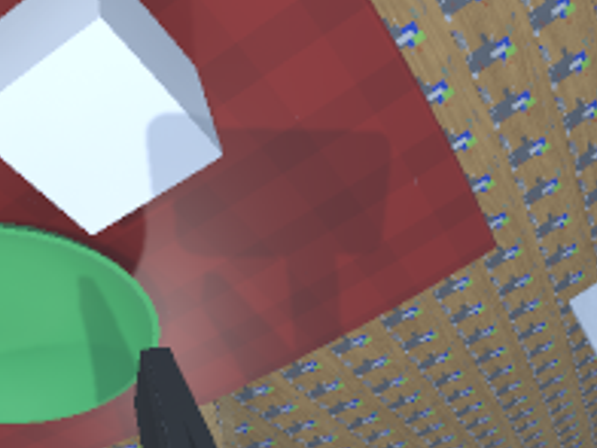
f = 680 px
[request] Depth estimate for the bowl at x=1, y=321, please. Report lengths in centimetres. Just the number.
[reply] 29.8
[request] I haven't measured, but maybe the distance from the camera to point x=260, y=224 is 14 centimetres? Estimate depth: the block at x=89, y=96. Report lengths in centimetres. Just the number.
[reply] 17.4
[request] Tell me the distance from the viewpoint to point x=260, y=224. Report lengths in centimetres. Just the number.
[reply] 30.2
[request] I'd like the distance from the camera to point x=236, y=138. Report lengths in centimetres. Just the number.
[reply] 26.5
